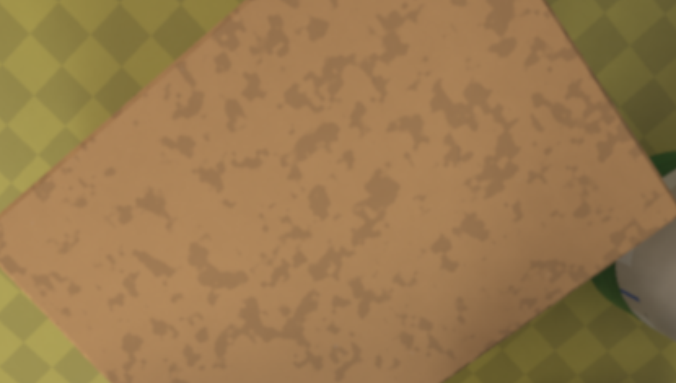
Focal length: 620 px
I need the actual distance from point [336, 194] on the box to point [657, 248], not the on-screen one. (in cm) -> Roughly 8.3 centimetres.
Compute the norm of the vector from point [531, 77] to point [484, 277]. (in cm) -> Close to 3 centimetres.
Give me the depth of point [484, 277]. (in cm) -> 9.8 centimetres.
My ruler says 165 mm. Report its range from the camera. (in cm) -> From what you told me, 16.5 centimetres.
